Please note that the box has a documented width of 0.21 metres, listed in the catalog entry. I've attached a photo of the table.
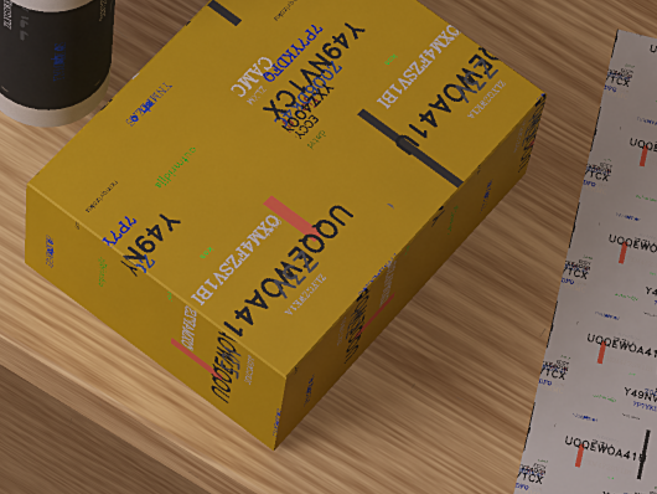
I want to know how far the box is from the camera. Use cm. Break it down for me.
Actual span = 21.0 cm (from the question)
Edge pixels: (129, 340), (429, 9)
Apparent span = √((429 - 129)² + (340 - 9)²) = 447 px
Focal length ≈ 3550 px
Depth = focal length × actual span / apparent span = 3550 × 21.0 / 447 = 166.8 cm
